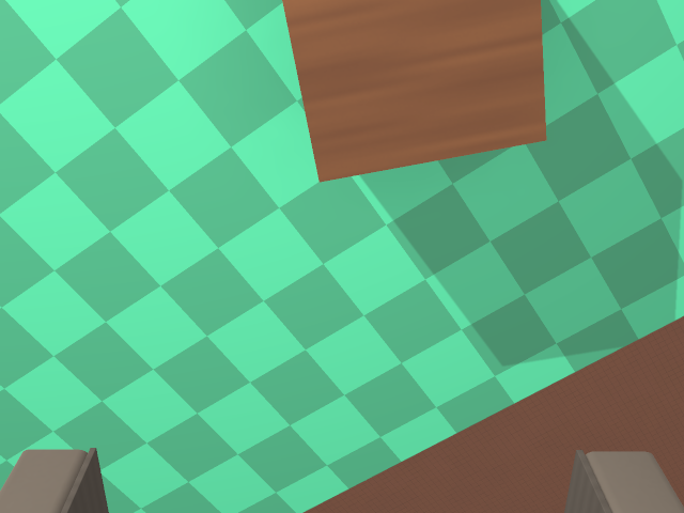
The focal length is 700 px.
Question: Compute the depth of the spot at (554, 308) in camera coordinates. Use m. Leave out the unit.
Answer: 0.254

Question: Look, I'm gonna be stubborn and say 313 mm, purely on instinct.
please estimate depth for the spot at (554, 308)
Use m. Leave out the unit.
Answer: 0.254

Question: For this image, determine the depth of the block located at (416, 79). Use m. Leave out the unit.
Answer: 0.159

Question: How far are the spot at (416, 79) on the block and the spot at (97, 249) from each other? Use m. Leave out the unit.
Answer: 0.131

